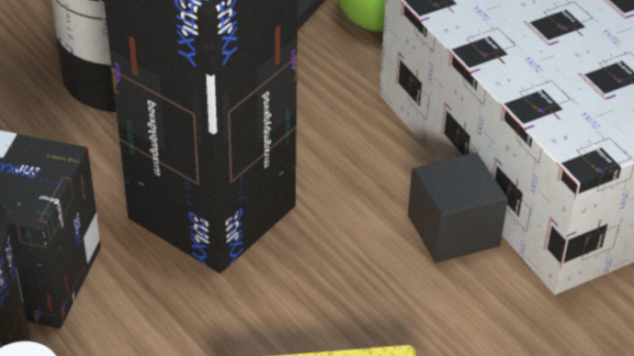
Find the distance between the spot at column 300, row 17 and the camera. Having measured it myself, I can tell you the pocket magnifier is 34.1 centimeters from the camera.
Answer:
Roughly 96.6 centimeters
